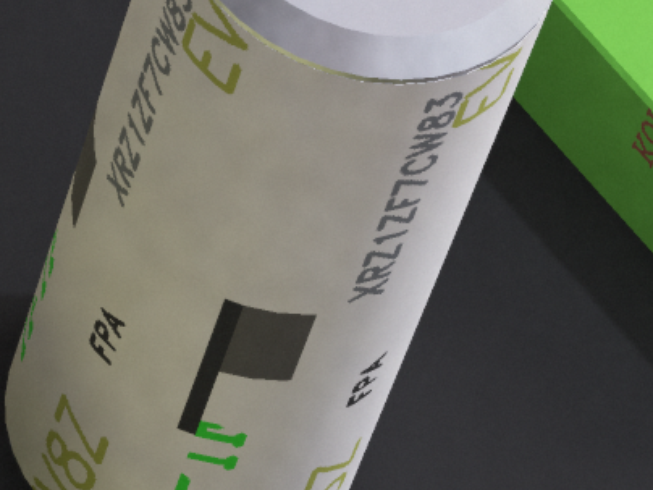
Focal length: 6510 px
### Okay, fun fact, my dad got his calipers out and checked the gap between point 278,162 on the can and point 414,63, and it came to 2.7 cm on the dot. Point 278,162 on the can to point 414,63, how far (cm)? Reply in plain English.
2.7 cm, as you mentioned.

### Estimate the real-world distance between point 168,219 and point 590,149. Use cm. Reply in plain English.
I get 13.5 cm.

